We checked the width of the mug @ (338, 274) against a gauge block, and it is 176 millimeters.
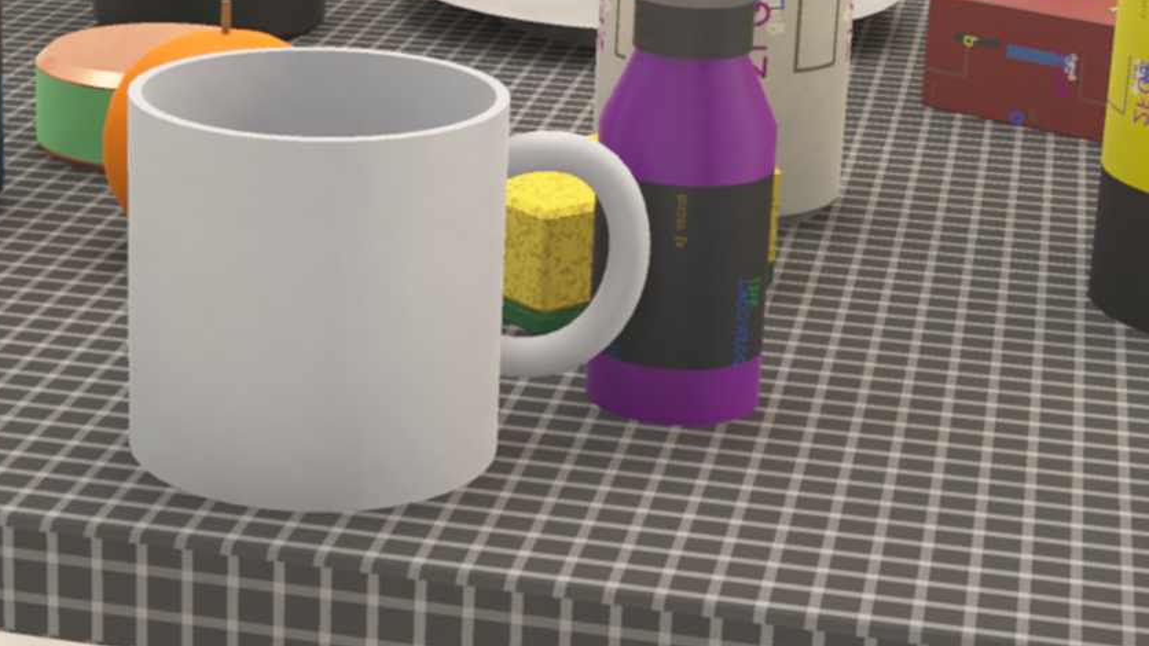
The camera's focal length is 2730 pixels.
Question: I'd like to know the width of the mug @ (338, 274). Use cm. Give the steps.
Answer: Physical size = 17.6 cm (given)
No estimate is needed, so the answer is 17.6 cm.
